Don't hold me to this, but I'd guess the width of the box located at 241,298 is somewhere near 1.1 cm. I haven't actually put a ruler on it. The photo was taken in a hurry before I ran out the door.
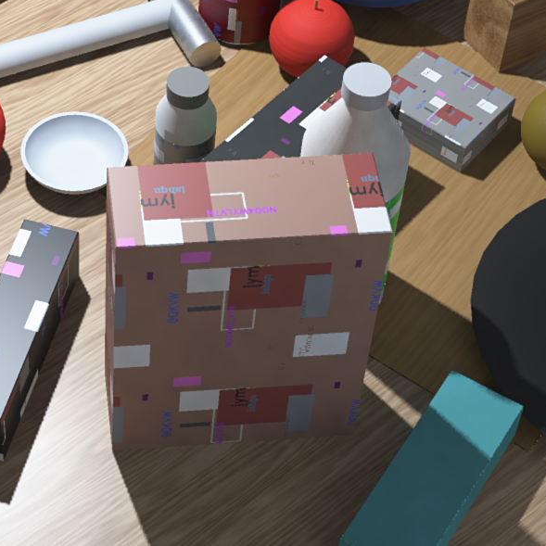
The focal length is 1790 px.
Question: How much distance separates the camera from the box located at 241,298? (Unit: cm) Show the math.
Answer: Actual size ~ 16.4 cm
Endpoints: (106, 309), (380, 294)
Apparent size = sqrt((380 - 106)**2 + (309 - 294)**2) = 274 px
Distance from the camera = focal length * actual size / apparent size = 1790 * 16.4 / 274 = 107.1 cm
